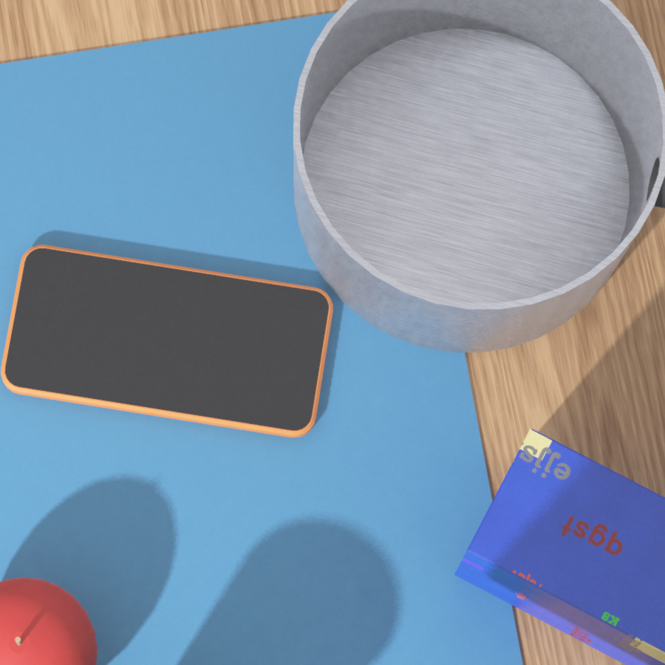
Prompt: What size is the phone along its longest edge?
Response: 0.15 metres

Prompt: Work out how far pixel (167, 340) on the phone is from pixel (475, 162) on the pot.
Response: 0.17 metres

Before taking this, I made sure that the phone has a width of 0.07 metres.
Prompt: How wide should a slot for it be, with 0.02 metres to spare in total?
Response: 0.09 metres

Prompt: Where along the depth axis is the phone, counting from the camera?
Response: 1.28 metres

